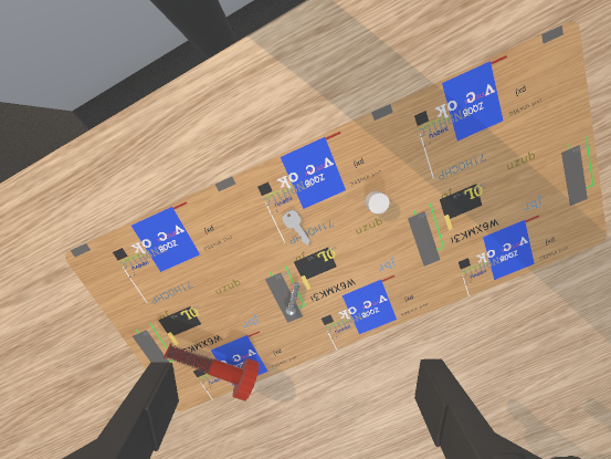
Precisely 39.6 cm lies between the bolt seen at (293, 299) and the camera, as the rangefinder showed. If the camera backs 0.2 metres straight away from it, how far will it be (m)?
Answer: That comes to 0.596 metres.
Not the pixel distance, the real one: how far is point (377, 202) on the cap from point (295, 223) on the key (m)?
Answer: It comes to 0.1 metres.
